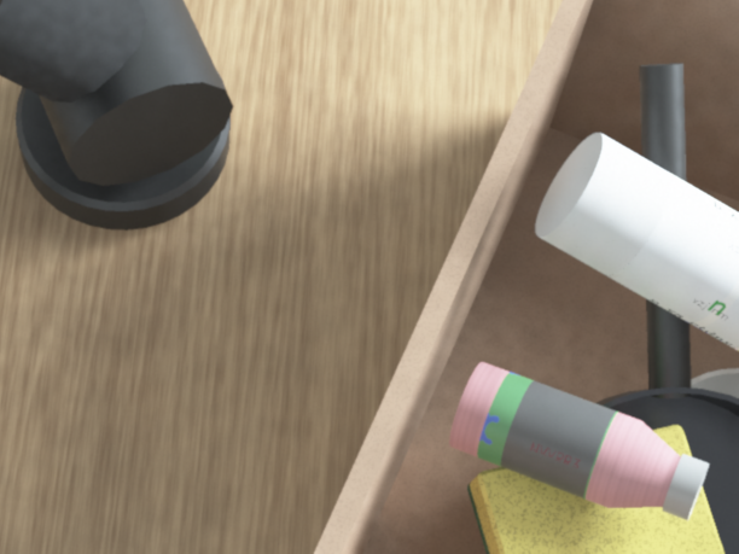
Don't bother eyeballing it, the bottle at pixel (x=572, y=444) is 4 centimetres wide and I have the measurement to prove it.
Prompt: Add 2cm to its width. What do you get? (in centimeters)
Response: 6cm.

